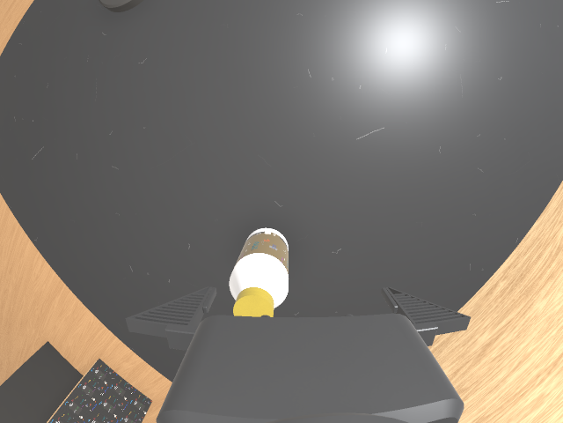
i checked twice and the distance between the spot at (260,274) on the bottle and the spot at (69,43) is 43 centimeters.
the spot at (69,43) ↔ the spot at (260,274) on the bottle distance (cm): 43
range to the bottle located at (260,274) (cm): 22.1
